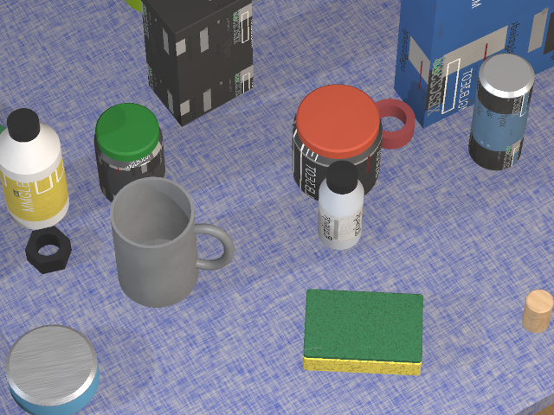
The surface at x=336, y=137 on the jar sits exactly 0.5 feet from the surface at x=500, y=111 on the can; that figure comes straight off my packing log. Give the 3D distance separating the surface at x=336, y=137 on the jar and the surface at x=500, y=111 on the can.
0.5 feet.
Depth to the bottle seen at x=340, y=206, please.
~6 feet.
